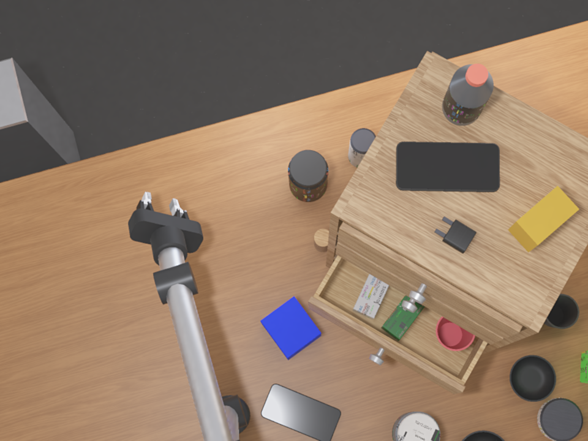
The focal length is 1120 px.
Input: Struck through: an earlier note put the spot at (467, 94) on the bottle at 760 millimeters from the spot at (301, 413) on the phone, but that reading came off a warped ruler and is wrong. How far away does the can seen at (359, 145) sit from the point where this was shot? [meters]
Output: Around 2.21 meters.
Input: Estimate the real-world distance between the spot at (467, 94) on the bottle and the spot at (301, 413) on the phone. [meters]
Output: Around 0.88 meters.
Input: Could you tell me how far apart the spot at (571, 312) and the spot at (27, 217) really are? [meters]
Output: Estimated: 1.13 meters.
